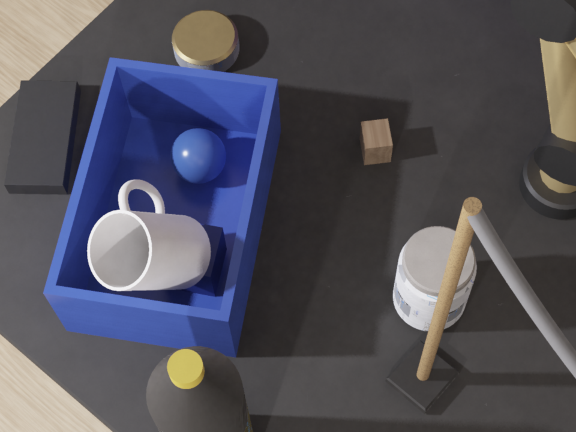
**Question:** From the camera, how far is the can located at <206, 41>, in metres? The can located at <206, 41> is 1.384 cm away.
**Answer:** That 1.384 cm doesn't fit this picture. I'd estimate 1.384 meters.

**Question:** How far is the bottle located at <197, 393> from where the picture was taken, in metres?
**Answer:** Its depth is about 0.932 meters.

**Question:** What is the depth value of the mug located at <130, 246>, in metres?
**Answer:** Maybe 1.19 meters.

